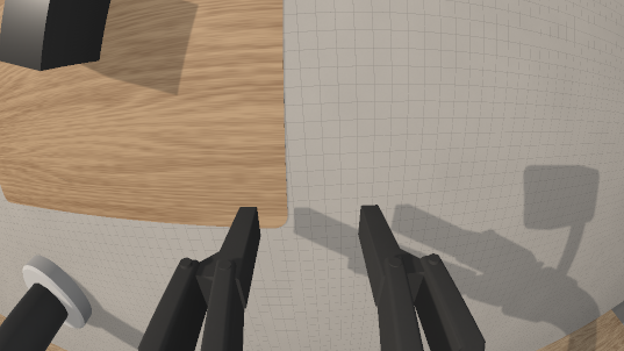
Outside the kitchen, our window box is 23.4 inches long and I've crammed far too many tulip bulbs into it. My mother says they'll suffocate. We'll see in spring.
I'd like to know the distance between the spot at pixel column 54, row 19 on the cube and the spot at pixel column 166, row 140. about 3.4 inches
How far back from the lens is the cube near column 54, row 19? about 2.8 inches
